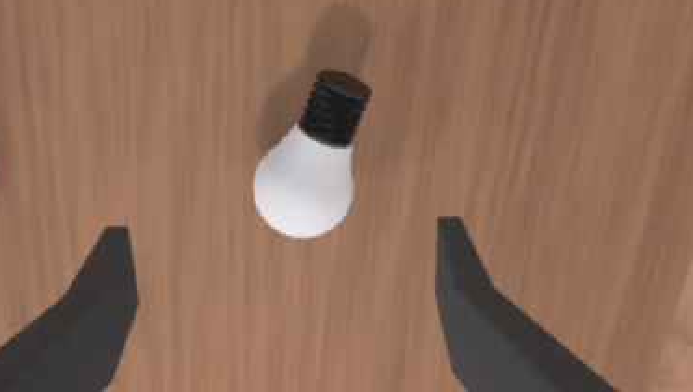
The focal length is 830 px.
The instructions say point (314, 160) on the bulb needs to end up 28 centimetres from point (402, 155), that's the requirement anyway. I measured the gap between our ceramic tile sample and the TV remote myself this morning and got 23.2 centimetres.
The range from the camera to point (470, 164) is 26.3 centimetres.
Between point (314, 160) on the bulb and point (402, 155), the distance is 3.9 centimetres.
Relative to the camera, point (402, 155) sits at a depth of 26.1 centimetres.
